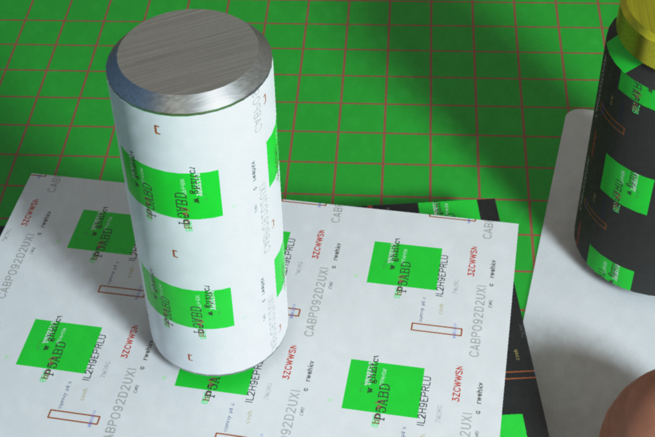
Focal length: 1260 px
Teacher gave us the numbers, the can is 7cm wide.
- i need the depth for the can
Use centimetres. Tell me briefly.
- The camera is 54.7 cm from the can.
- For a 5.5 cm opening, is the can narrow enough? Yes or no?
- No.
